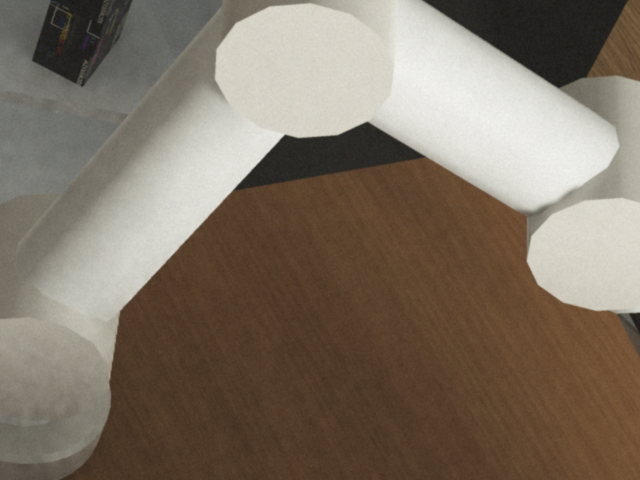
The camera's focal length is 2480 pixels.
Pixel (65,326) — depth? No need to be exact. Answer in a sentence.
It's 1.6 m away.

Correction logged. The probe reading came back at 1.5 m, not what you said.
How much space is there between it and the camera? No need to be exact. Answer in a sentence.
The camera is 1.5 m from pixel (65,326).

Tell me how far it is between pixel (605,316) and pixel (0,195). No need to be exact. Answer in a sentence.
It comes to 1 m.

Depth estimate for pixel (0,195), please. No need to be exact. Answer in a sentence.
That's 2.7 m.

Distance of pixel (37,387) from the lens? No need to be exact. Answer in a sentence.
The depth is 1.5 m.

